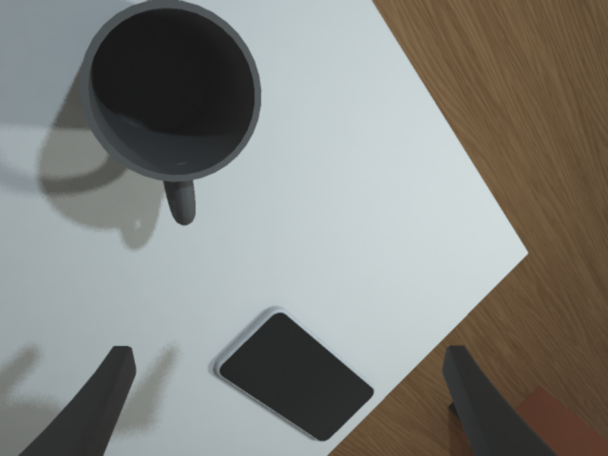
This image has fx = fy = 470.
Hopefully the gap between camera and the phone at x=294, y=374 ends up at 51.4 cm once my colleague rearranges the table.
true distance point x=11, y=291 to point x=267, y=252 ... 17 cm
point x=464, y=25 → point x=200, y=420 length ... 105.5 cm
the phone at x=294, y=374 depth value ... 40.3 cm
